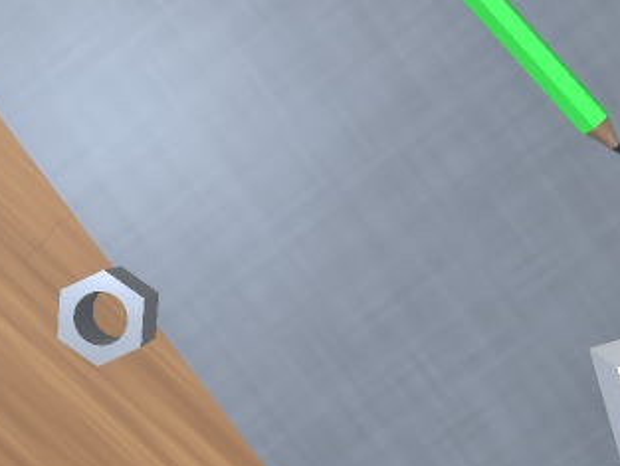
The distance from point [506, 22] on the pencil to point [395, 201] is 2.4 inches.
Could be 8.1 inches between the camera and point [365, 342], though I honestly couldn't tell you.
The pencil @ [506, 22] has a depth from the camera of 7.5 inches.
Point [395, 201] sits 8.1 inches from the camera.
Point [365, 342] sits 8.2 inches from the camera.
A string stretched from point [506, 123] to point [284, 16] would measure 3 inches.
